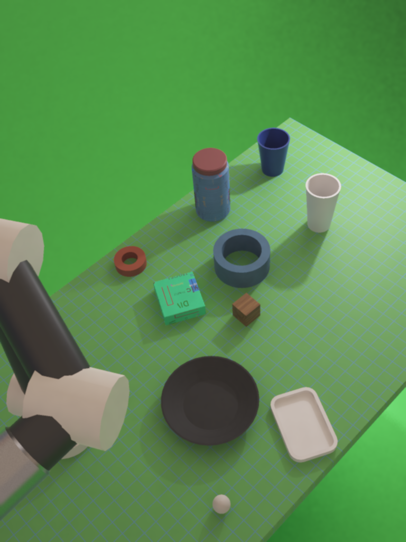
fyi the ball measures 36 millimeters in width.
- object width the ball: 36 millimeters
